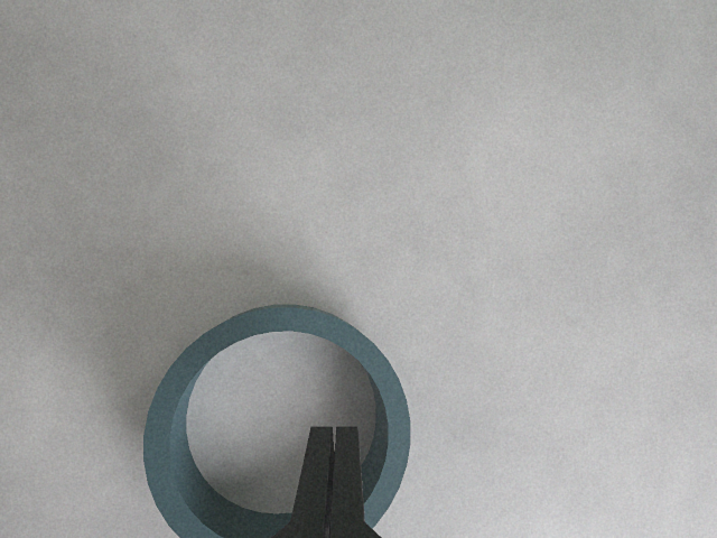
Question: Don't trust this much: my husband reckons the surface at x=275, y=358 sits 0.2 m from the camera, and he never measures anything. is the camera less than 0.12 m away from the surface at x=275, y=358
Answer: No

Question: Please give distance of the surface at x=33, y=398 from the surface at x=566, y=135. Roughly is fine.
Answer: 0.25 m

